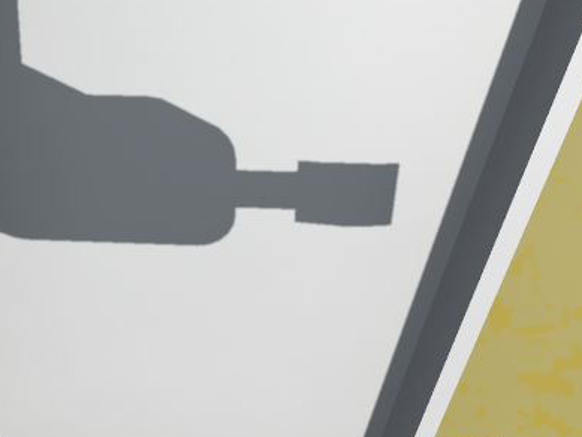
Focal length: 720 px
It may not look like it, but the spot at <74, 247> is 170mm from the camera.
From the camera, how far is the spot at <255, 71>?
149mm.
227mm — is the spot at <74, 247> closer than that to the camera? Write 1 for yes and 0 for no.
1
